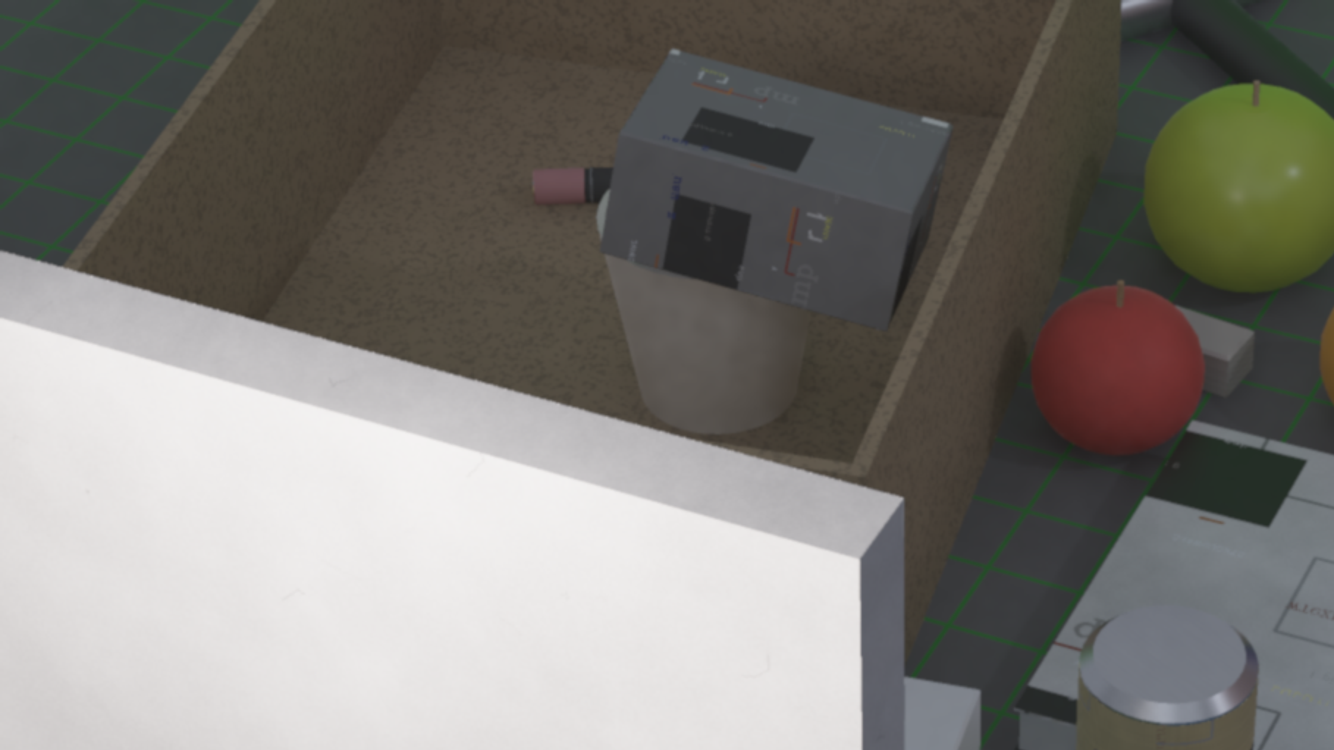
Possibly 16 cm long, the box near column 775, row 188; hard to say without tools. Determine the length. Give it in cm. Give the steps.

Distance from the camera ≈ 136.4 cm
Endpoints: (617, 146), (929, 230)
Size in pixels = √((929 − 617)² + (230 − 146)²) = 323 px
Focal length ≈ 3890 px
Physical size = distance from the camera × size in pixels / focal length = 136.4 × 323 / 3890 = 11.3 cm
